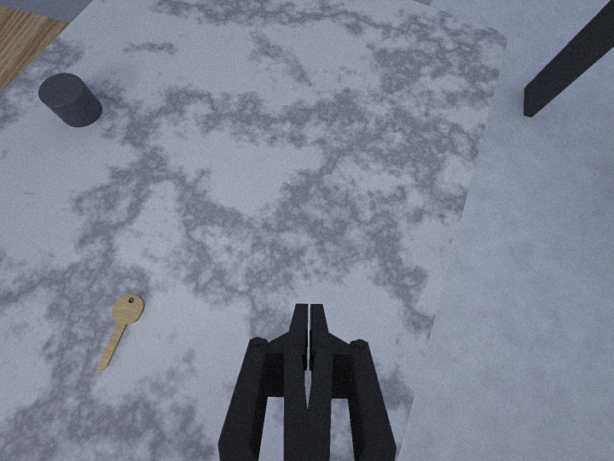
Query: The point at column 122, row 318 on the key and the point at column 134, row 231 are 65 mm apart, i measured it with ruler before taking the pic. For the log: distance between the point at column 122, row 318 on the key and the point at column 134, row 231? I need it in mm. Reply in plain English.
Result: The direct distance between the point at column 122, row 318 on the key and the point at column 134, row 231 works out to 65 mm.
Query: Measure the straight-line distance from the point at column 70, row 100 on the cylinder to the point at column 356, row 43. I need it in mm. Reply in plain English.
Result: Taking depth into account, the point at column 70, row 100 on the cylinder and the point at column 356, row 43 are 268 mm apart.
